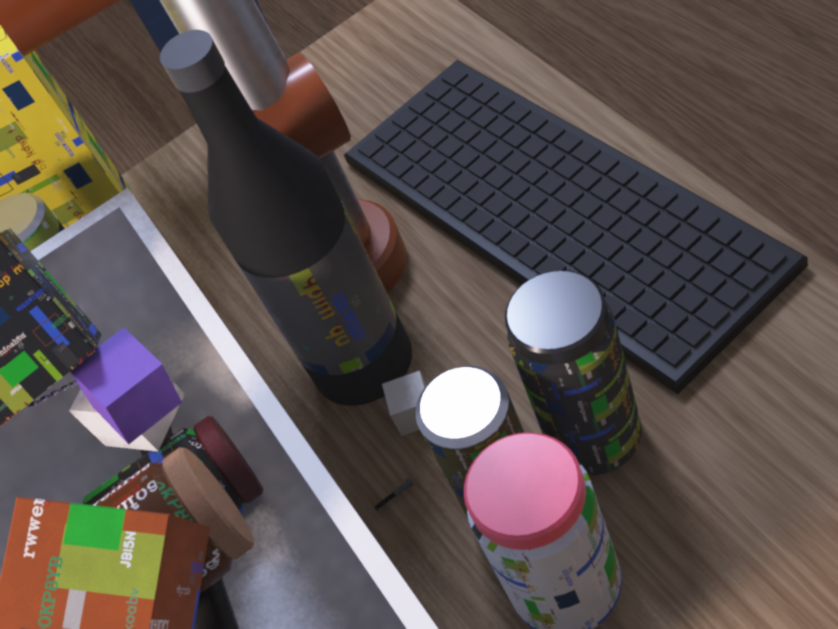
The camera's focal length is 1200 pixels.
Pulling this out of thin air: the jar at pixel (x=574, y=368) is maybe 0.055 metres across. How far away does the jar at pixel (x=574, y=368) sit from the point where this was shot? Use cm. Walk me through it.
Physical size ≈ 6.0 cm
Edges: (524, 386), (624, 360)
Apparent size = √((624 − 524)² + (386 − 360)²) = 103 px
Depth = focal length × physical size / apparent size = 1200 × 6.0 / 103 = 69.9 cm
